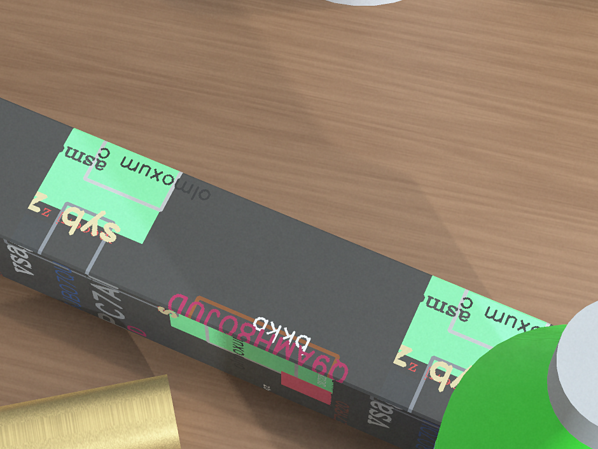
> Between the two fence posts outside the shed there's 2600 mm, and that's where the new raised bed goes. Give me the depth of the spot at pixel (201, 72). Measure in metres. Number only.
0.607
